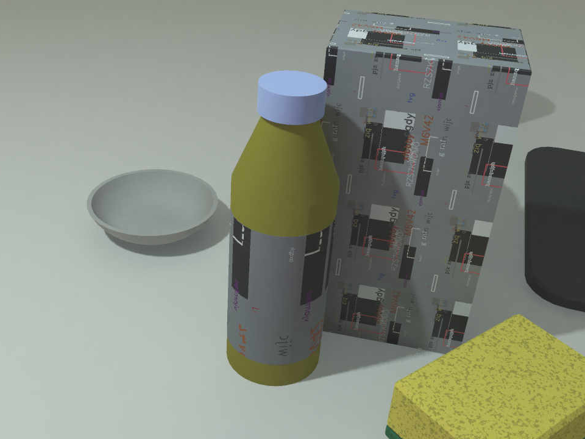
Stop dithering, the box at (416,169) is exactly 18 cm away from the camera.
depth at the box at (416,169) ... 18 cm
